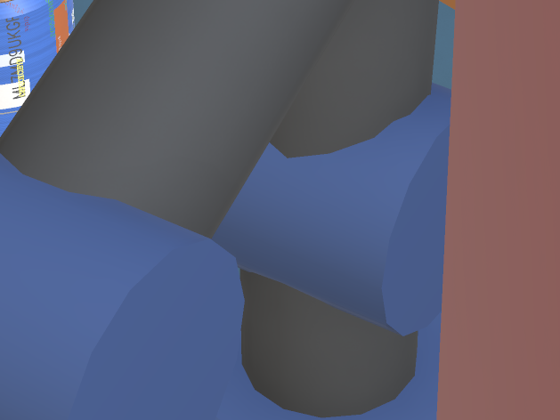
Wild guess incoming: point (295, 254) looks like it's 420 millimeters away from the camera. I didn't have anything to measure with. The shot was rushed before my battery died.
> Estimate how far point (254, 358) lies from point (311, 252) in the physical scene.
92 millimeters
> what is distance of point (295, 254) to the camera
1005 millimeters
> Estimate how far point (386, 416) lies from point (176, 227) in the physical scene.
308 millimeters
